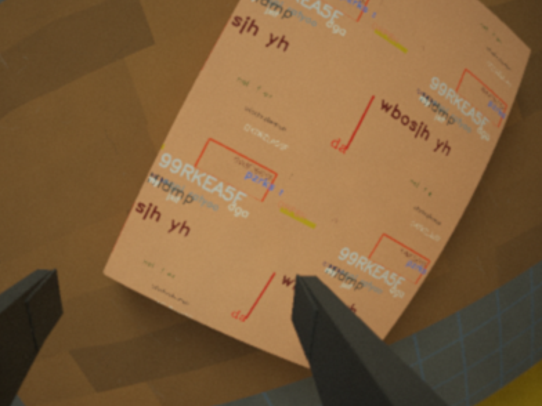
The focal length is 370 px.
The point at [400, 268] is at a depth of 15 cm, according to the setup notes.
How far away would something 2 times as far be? 30 cm
